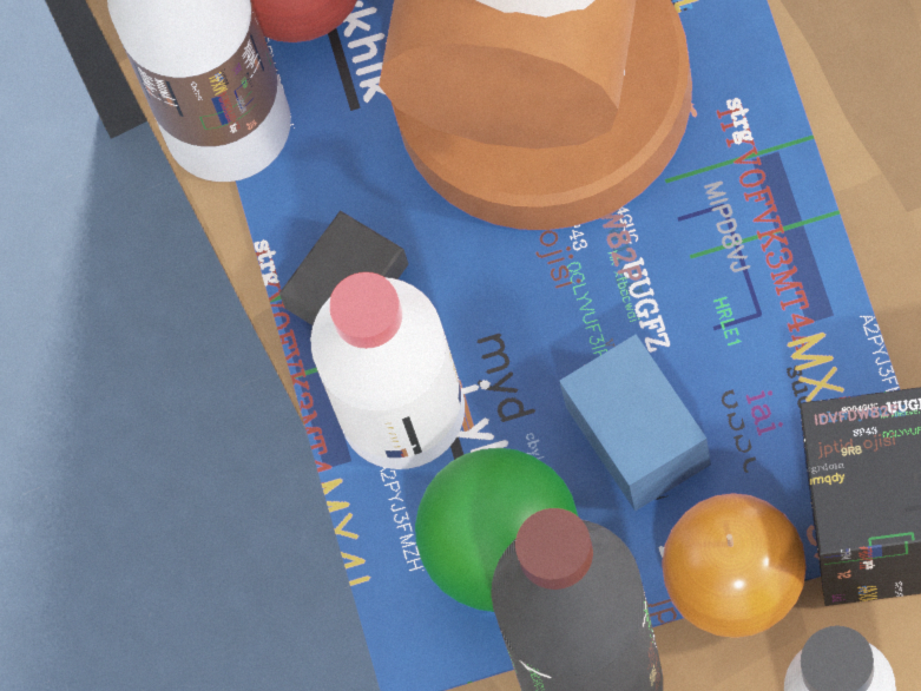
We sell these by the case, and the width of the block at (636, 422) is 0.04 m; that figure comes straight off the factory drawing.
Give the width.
The answer is 0.04 m.
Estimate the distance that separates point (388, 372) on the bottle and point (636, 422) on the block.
Straight line: 0.11 m.
